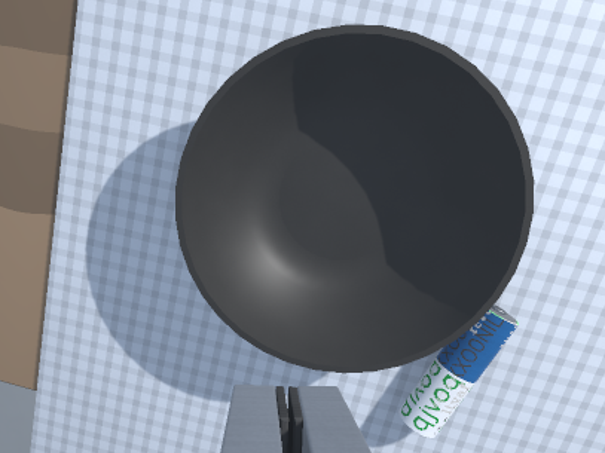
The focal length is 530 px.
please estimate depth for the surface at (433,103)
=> ~0.229 m.
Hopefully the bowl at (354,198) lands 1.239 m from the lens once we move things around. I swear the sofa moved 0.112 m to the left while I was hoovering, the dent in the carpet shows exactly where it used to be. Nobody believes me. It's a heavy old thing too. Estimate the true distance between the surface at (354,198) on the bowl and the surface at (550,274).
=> ~0.099 m.
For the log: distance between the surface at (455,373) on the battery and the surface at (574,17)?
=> ~0.16 m.
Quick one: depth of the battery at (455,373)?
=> ~0.253 m.
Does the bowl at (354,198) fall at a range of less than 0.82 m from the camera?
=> Yes.
